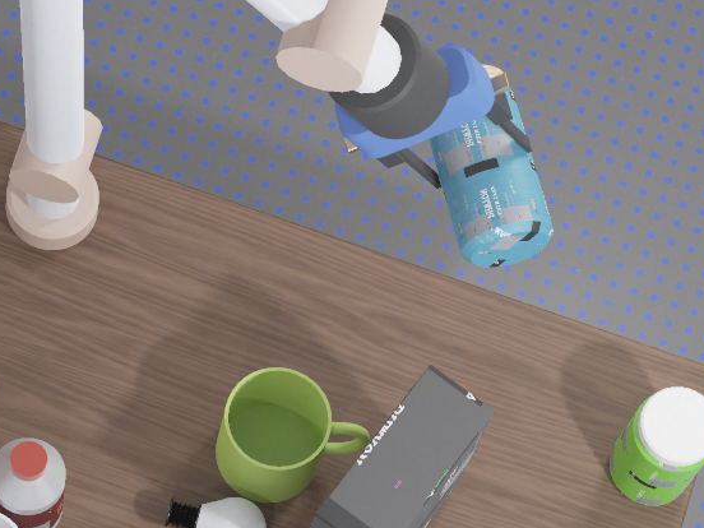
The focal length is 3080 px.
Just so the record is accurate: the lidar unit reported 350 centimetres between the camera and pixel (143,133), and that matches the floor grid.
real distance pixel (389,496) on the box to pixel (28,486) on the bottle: 30 centimetres.
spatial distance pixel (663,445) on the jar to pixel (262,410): 35 centimetres.
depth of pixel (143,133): 350 centimetres.
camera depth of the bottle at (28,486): 251 centimetres.
